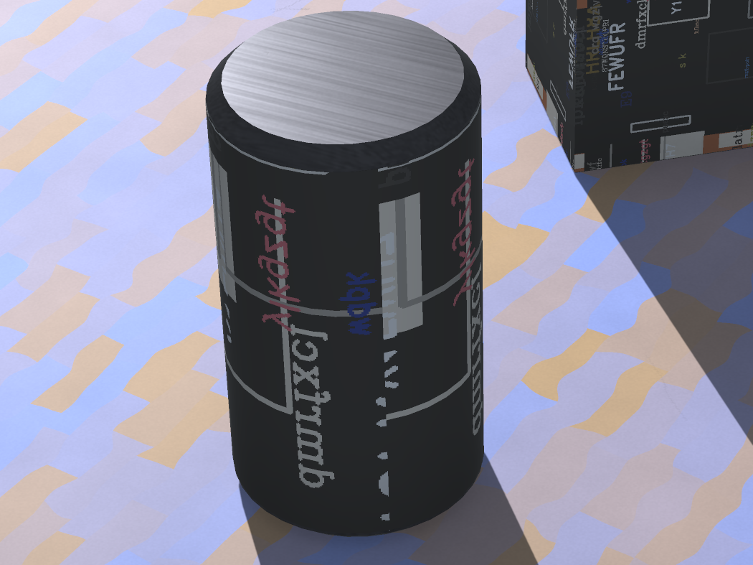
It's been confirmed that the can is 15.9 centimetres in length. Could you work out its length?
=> 15.9 centimetres.
